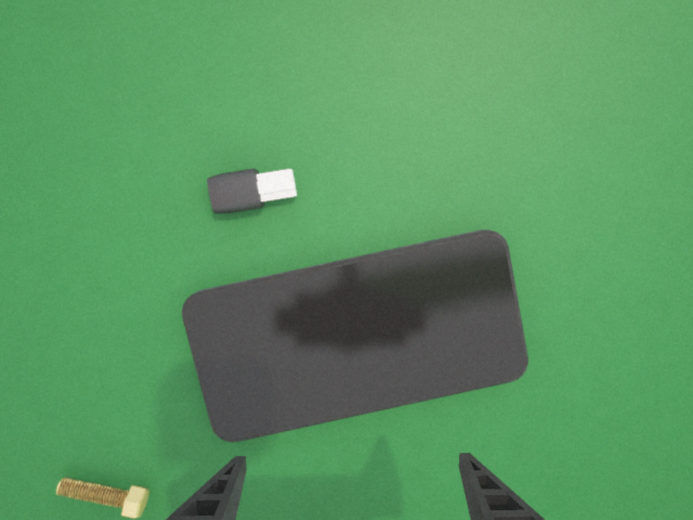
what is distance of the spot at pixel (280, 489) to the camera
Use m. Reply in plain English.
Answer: I'd say 0.261 metres.
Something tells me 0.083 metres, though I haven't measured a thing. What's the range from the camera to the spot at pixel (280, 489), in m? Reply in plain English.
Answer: About 0.261 metres.
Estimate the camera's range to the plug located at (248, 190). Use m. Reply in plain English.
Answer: Looks like 0.23 metres.
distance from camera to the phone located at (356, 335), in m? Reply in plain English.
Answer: Its depth is about 0.242 metres.
